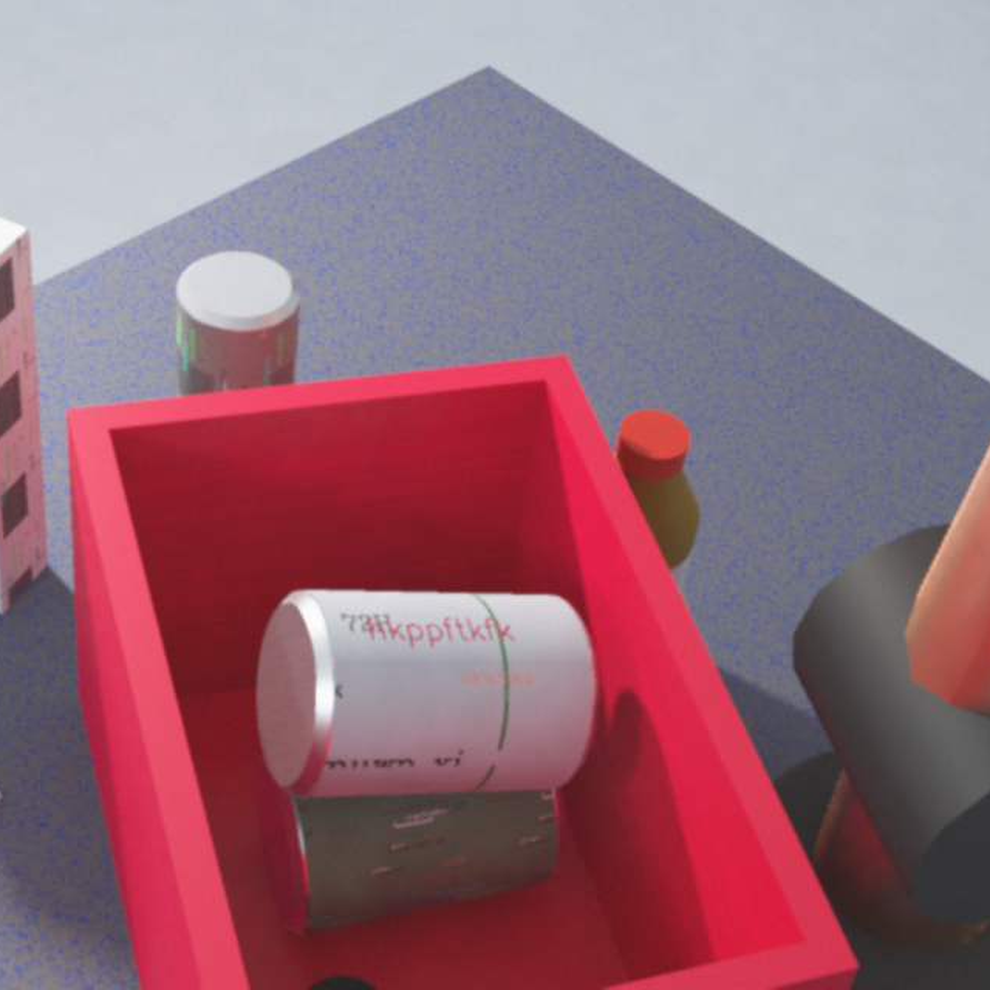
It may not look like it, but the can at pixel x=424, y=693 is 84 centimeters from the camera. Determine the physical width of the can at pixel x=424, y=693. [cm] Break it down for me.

Depth ≈ 84.0 cm, as given
Endpoints: (427, 594), (427, 792)
Size in the image = 792 - 594 = 198 px
Focal length ≈ 2020 px
Actual size = depth * size in the image / focal length = 84.0 * 198 / 2020 = 8.2 cm
